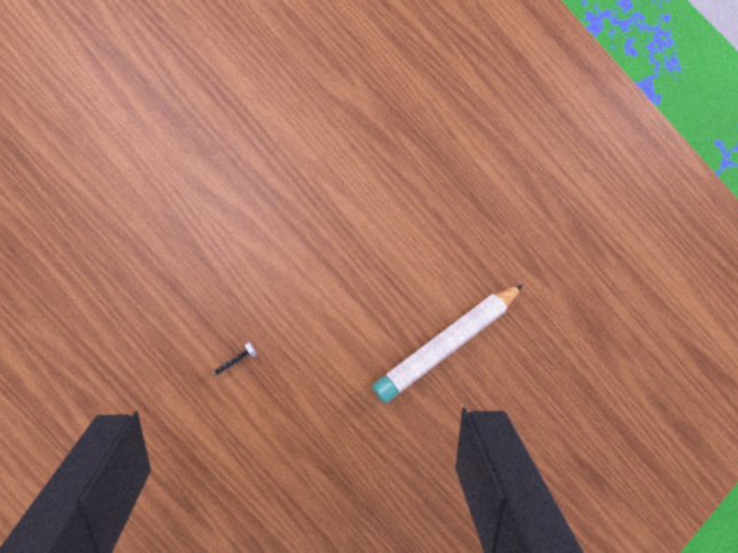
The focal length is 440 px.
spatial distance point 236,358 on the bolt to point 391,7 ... 19.1 centimeters
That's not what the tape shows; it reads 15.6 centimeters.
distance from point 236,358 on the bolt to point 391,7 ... 15.6 centimeters
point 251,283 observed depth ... 16.3 centimeters
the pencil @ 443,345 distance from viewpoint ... 16.9 centimeters
